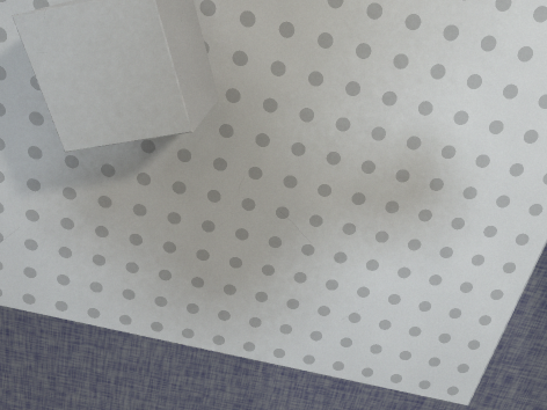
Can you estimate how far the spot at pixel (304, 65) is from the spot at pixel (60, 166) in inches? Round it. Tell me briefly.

Looks like 6in.

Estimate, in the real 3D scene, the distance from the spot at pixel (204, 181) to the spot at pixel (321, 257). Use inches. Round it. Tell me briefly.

That's roughly 3in.

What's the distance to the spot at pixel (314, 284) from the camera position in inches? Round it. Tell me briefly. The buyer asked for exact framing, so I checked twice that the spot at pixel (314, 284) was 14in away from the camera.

It's 14in away.

